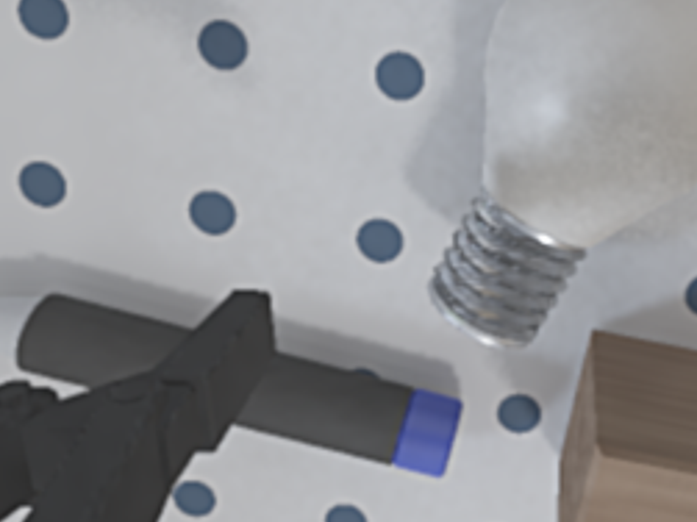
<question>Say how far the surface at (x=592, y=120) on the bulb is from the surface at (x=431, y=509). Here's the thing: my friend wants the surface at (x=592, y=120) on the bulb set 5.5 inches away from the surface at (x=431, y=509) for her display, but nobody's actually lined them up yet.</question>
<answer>5.1 inches.</answer>
